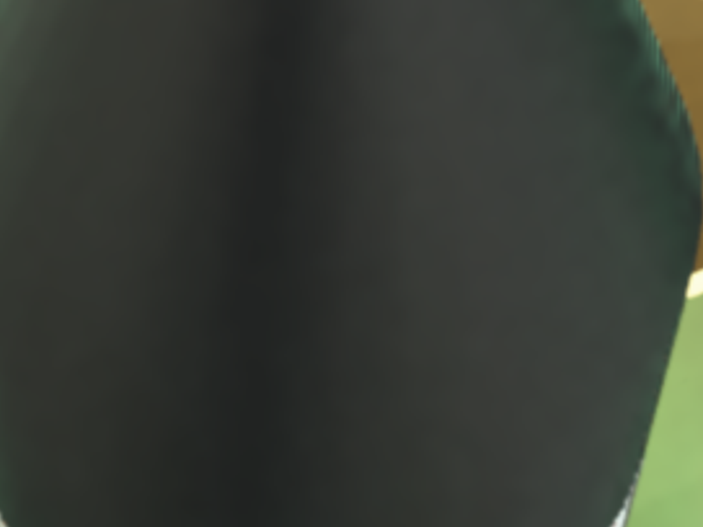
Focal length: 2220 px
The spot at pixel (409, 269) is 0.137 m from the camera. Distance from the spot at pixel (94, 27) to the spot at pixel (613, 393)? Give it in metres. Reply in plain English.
In the real scene, the spot at pixel (613, 393) and the spot at pixel (94, 27) are separated by 0.044 m, point to point.
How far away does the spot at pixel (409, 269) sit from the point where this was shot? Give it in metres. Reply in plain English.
The spot at pixel (409, 269) has a depth from the camera of 0.137 m.
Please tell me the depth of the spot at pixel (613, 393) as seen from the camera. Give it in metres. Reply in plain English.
The depth of the spot at pixel (613, 393) is 0.151 m.
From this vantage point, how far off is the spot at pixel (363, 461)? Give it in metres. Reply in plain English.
The range from the camera to the spot at pixel (363, 461) is 0.144 m.
